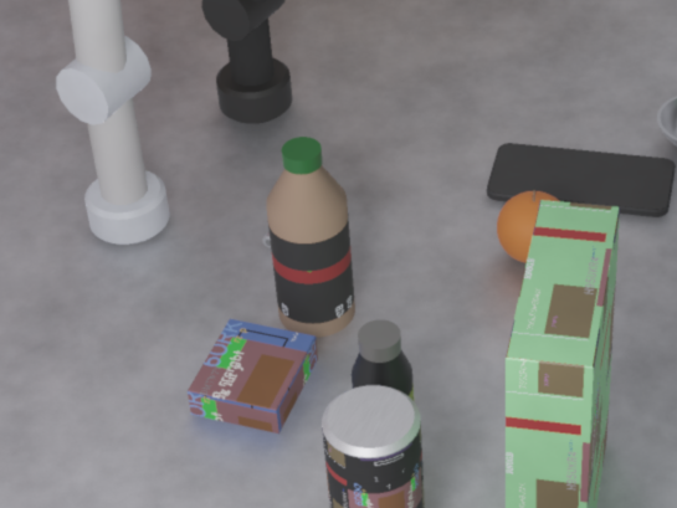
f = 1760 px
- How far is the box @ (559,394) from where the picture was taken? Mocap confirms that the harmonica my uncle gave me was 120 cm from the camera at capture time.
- The box @ (559,394) is at a depth of 106.7 cm.
